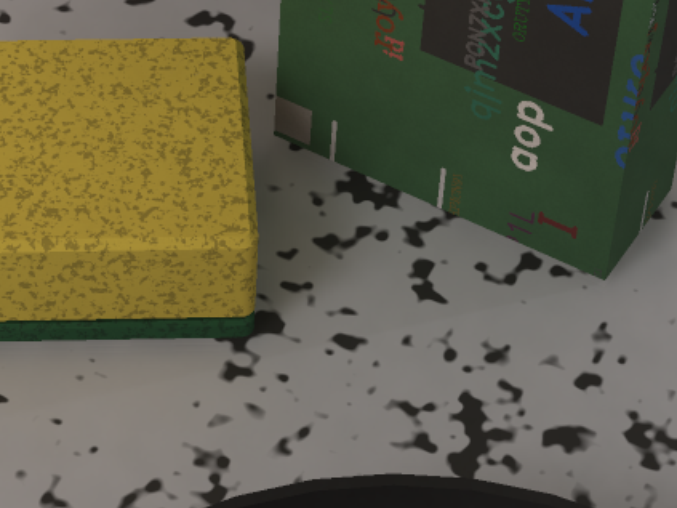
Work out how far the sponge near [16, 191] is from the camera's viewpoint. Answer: 24.8 inches.
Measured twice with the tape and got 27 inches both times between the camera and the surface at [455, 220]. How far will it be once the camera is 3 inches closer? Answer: 24 inches.
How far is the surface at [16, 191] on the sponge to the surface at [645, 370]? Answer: 6 inches.
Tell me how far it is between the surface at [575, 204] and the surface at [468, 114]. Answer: 1.3 inches.
